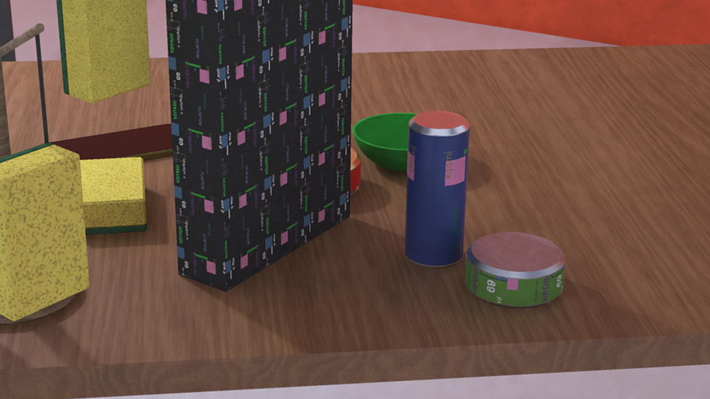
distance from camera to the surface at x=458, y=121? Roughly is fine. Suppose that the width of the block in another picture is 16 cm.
115 cm.
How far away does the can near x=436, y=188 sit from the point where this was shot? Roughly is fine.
115 cm.
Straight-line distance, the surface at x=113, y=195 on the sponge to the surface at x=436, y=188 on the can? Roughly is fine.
31 cm.
